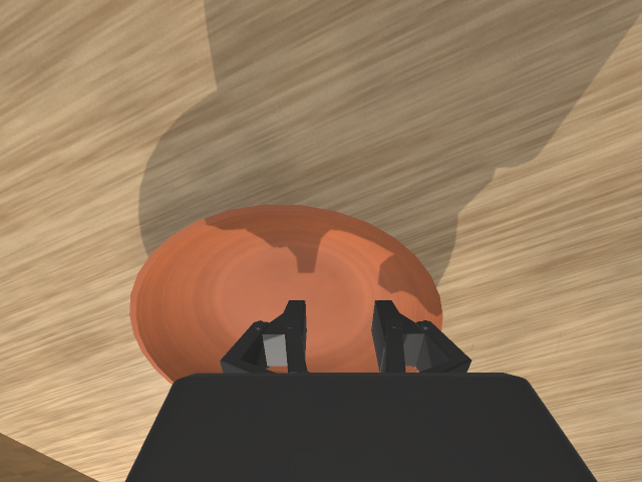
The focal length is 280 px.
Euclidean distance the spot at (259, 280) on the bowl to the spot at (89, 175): 10.2 cm
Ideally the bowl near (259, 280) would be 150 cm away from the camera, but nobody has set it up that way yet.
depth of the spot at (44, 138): 13 cm
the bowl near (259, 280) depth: 17 cm
